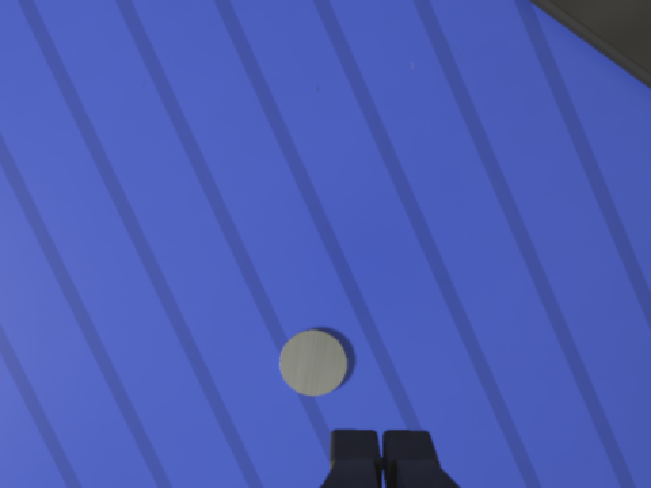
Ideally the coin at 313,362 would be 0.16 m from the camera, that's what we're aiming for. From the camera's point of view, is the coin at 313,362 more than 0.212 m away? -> yes
